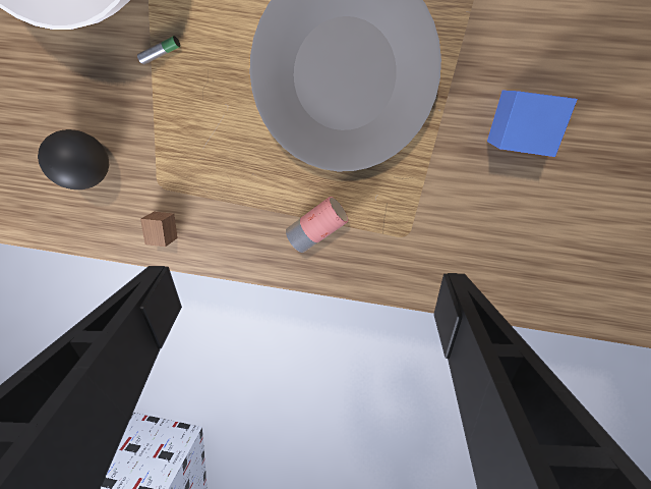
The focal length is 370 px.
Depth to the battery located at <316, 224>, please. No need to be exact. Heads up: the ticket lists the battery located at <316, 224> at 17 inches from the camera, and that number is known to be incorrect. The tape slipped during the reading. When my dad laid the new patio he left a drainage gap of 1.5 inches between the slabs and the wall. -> 15 inches
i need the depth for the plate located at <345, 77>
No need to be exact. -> 14 inches
